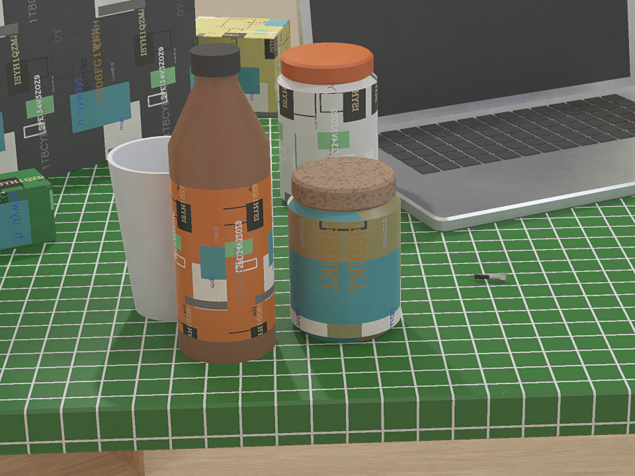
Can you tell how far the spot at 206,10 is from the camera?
around 4.414 m
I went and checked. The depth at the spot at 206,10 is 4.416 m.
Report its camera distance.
4.416 m
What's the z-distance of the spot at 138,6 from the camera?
around 1.343 m
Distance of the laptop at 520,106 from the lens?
around 1.451 m
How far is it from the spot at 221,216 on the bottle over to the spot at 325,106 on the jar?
around 0.262 m
